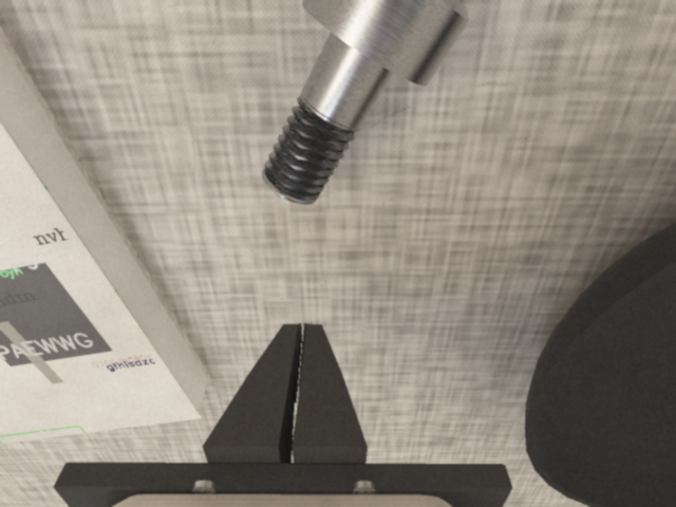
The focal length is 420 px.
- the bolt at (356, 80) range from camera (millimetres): 106
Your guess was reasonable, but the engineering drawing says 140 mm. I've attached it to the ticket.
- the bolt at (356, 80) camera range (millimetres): 140
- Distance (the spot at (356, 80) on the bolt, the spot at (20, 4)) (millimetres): 133
